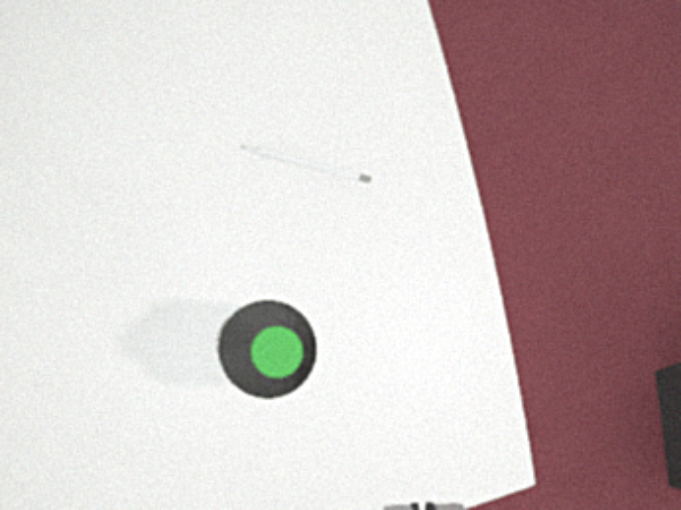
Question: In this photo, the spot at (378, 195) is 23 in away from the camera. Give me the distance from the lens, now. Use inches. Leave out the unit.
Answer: 23

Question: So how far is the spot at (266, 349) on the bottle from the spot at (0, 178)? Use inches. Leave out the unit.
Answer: 12.5

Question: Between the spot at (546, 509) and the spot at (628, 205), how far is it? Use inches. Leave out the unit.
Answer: 34.3

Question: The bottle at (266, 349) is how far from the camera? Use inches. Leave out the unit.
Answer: 14.7

